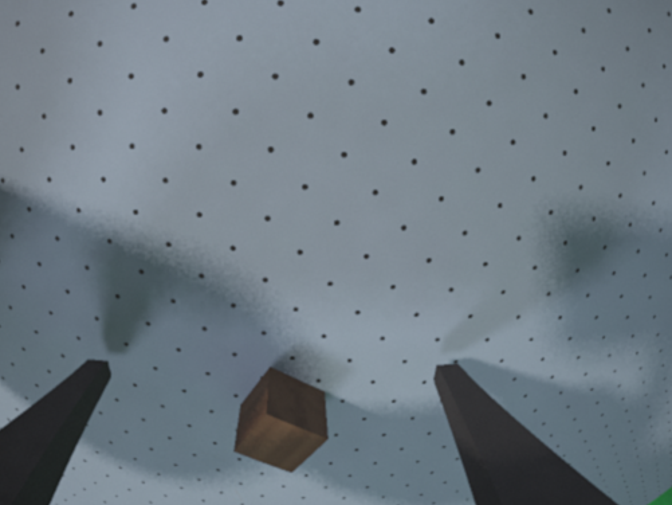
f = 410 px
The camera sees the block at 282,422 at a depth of 3.9 in.
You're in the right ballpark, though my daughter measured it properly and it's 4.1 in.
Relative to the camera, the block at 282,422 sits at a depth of 4.1 in.
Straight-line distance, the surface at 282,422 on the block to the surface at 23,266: 3.6 in.
